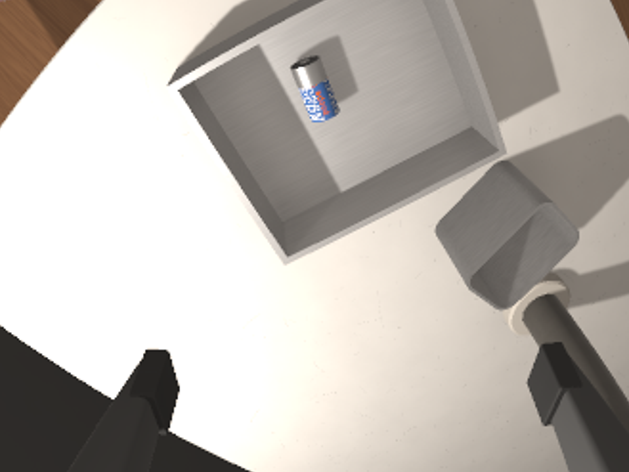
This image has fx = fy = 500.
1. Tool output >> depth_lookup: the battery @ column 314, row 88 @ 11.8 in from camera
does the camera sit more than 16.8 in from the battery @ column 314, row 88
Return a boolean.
False
